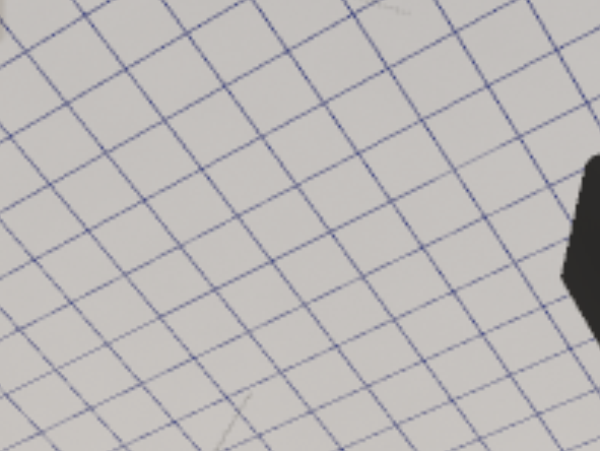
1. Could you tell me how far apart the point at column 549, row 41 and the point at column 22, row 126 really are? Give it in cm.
Roughly 8.3 cm in a straight line.
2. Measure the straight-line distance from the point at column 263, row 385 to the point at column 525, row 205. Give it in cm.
Somewhere around 5.7 cm.
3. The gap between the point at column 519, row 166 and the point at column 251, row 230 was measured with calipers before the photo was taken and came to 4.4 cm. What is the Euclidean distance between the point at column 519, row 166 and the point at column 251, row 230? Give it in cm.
It comes to 4.4 cm.
